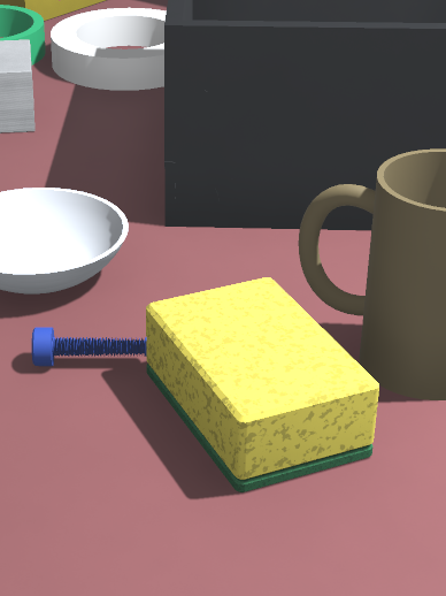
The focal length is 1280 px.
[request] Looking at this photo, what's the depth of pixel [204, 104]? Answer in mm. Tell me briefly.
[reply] Around 718 mm.
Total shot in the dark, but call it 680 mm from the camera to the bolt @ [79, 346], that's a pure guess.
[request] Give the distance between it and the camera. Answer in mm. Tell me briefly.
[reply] Looks like 620 mm.
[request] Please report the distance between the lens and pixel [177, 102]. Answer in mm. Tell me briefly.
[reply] Maybe 718 mm.
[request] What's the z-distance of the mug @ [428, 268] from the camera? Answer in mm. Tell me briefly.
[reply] Approximately 574 mm.
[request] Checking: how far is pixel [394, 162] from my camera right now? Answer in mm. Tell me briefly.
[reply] Roughly 604 mm.
